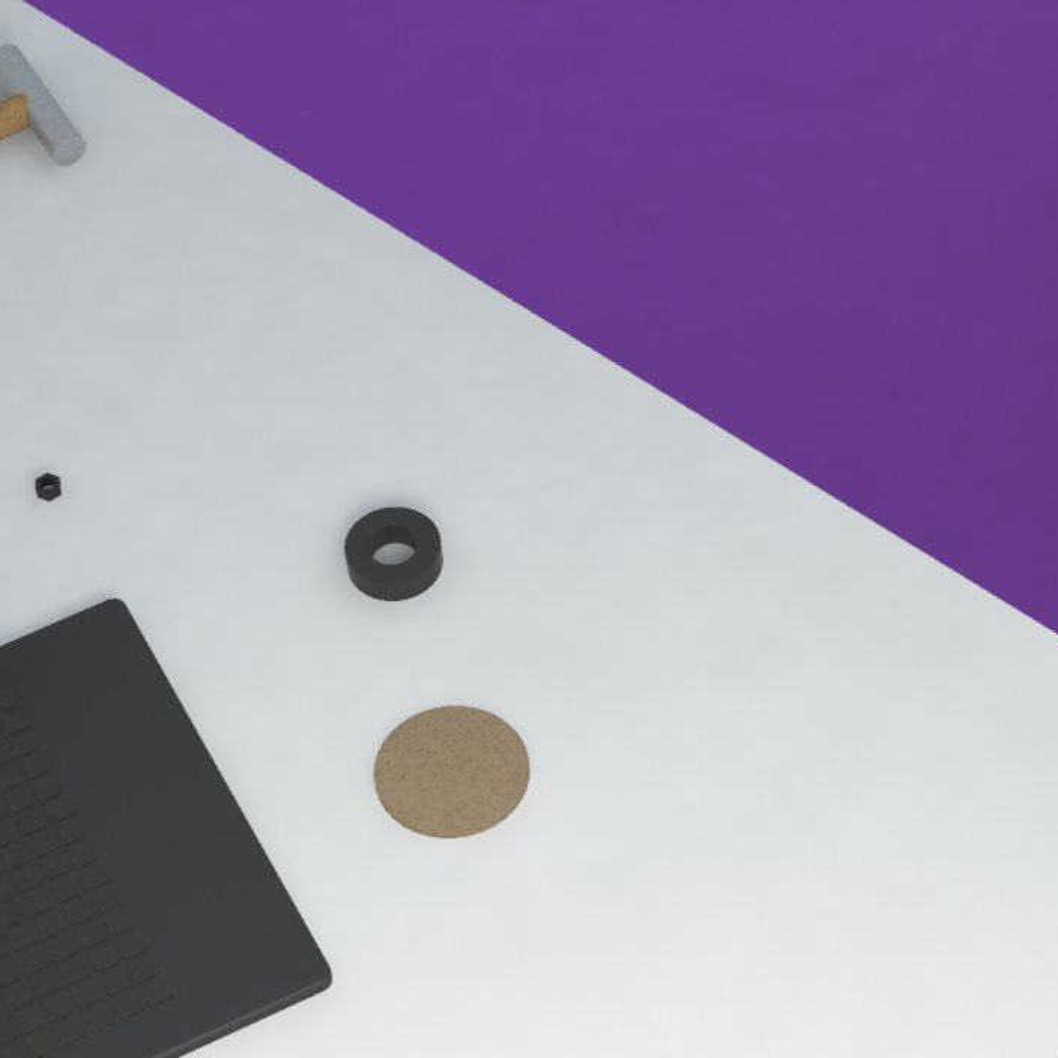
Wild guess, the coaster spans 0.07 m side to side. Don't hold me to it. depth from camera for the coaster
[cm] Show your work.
True span ≈ 9.6 cm
Edges: (374, 772), (528, 772)
Apparent span = 528 − 374 = 154 px
Focal length ≈ 3980 px
Distance from the camera = focal length × true span ÷ apparent span = 3980 × 9.6 ÷ 154 = 248.1 cm
